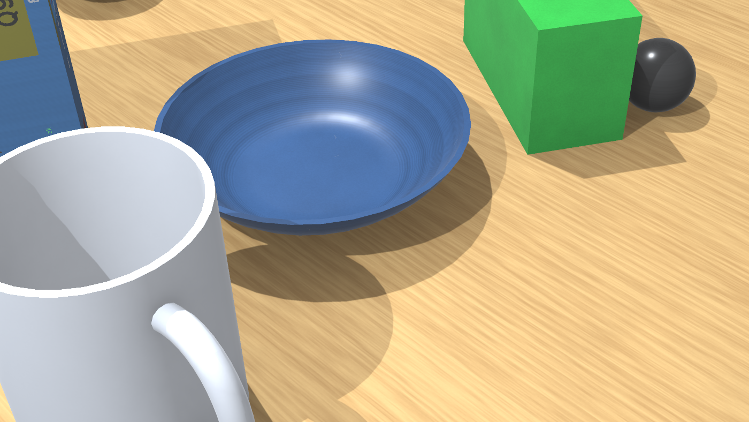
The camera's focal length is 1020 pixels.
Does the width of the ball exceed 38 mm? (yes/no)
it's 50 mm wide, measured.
Yes
